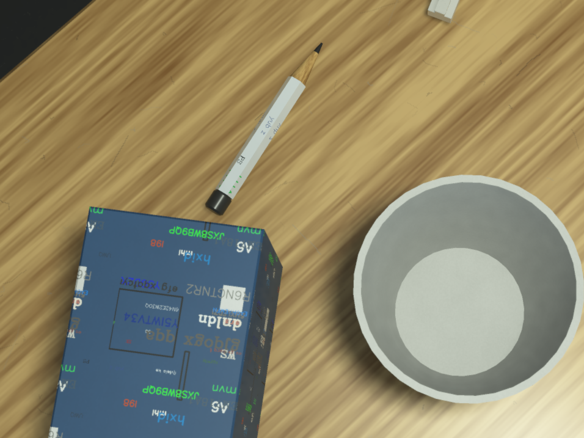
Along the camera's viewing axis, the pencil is 62.3 centimetres out.
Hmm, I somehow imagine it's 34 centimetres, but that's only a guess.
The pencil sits 62.3 centimetres from the camera.
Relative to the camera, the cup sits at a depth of 61.5 centimetres.
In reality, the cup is 9 centimetres wide.
